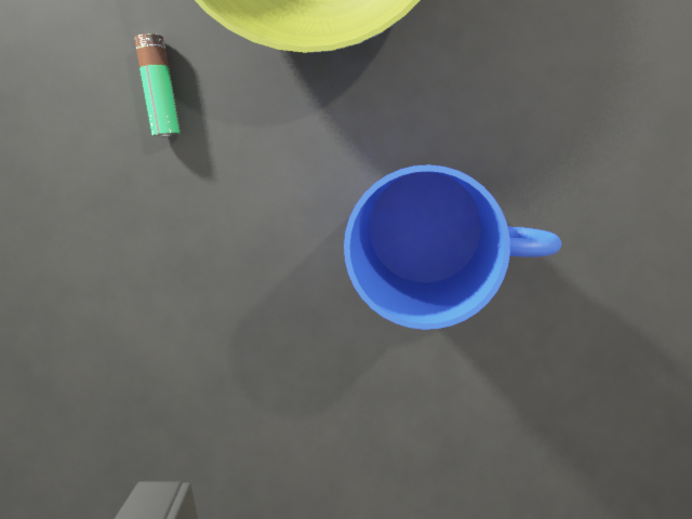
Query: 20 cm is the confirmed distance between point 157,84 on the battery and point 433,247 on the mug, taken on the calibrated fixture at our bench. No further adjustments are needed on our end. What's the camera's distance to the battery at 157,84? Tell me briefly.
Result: The range from the camera to the battery at 157,84 is 34.4 cm.
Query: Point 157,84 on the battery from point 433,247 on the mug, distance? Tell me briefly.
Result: Point 157,84 on the battery and point 433,247 on the mug are 20 cm apart.
